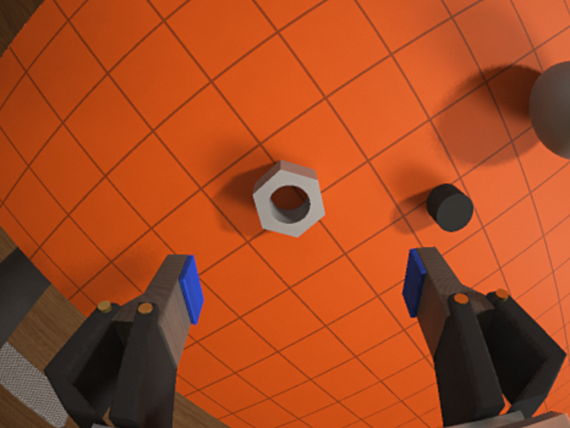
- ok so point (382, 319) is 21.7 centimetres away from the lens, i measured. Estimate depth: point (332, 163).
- Relative to the camera, point (332, 163) sits at a depth of 17.4 centimetres.
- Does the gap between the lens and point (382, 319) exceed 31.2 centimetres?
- No
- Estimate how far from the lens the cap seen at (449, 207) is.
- Along the camera's viewing axis, the cap seen at (449, 207) is 16.8 centimetres out.
